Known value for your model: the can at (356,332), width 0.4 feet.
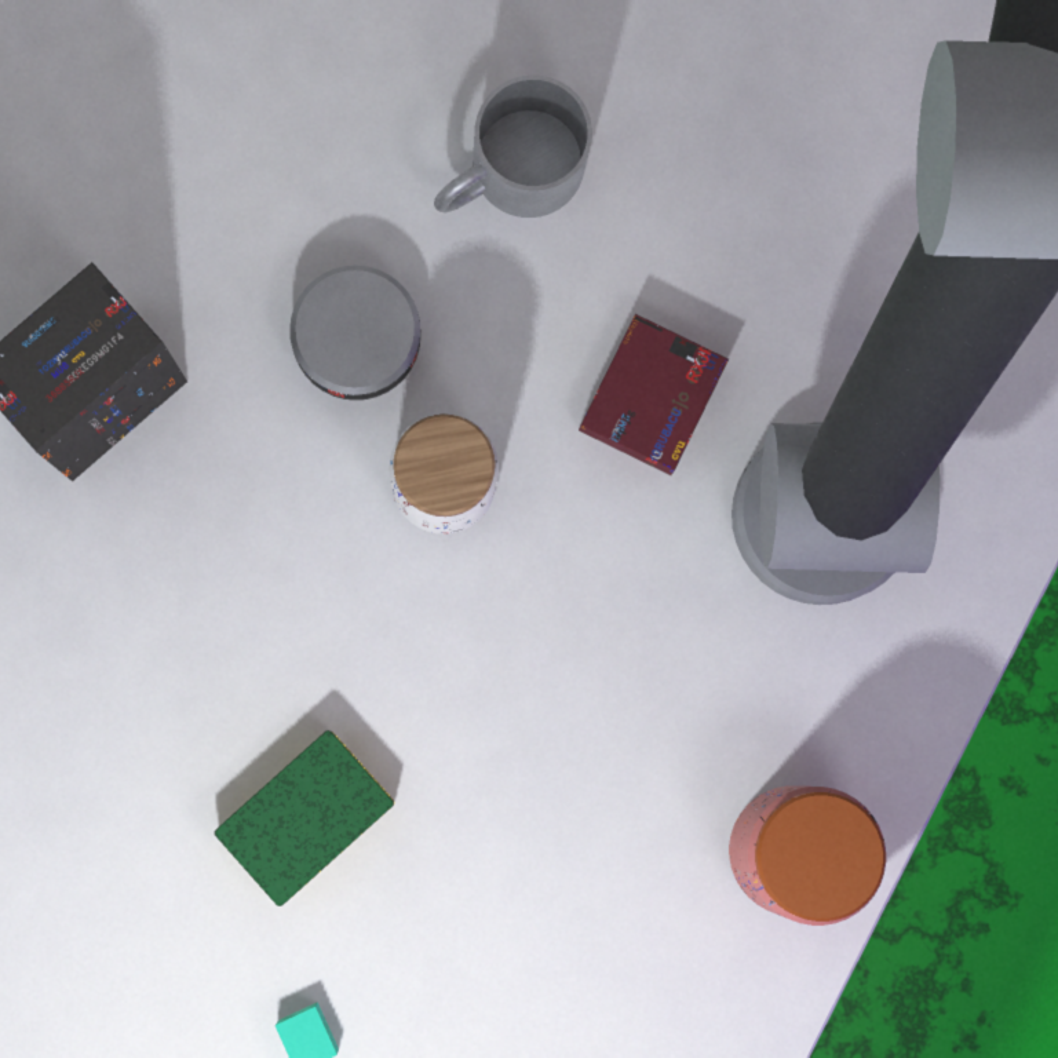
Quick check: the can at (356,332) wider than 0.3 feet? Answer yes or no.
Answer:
yes
